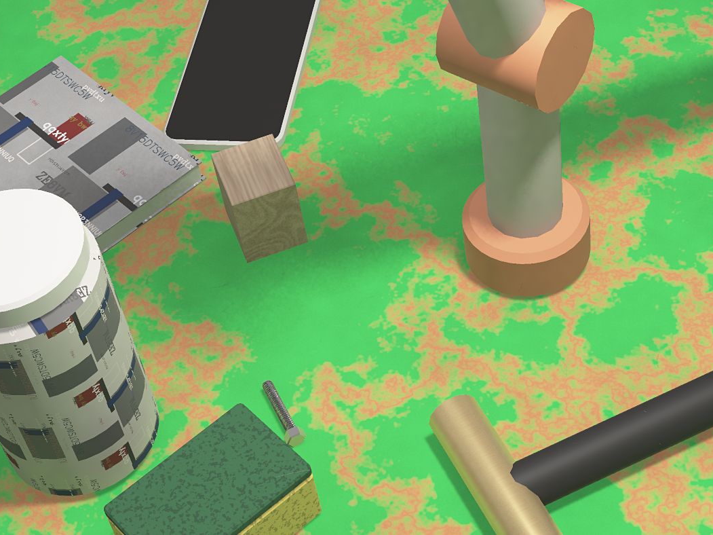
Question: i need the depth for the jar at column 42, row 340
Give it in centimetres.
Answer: around 71.1 cm

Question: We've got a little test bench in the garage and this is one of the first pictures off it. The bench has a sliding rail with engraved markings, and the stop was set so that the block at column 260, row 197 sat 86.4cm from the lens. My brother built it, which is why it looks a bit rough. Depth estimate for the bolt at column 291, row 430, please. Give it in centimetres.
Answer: around 80.8 cm

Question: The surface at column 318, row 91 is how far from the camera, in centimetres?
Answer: around 98.3 cm

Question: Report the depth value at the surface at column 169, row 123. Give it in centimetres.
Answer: around 96.8 cm

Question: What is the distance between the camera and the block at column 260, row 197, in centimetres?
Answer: 86.4 cm

